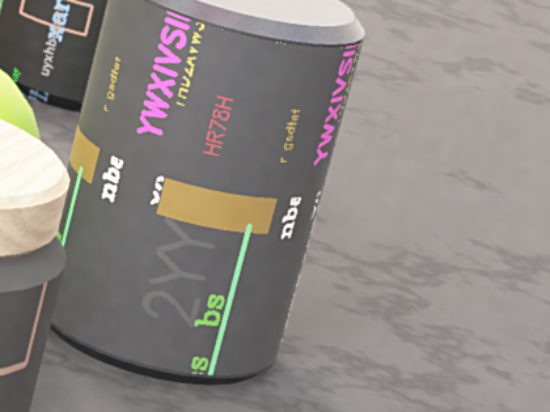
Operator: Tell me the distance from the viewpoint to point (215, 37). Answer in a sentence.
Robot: It's 74.6 cm away.
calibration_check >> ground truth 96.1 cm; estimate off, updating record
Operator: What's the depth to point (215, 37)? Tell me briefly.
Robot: 96.1 cm, going by the figure you gave.
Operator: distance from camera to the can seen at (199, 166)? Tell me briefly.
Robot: Depth: 97.4 cm.
